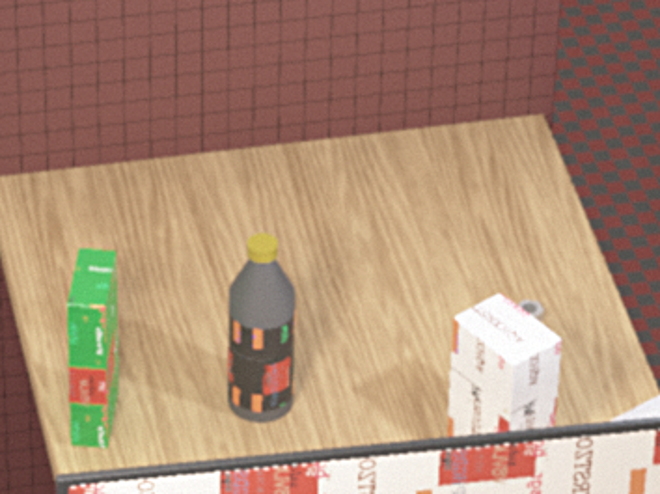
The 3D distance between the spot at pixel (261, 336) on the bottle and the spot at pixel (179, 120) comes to 0.44 m.
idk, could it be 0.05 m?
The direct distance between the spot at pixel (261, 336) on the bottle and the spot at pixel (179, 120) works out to 0.44 m.
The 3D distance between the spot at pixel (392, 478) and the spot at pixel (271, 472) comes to 0.1 m.
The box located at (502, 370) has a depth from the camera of 3.91 m.
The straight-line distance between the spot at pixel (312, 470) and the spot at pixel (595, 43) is 2.61 m.
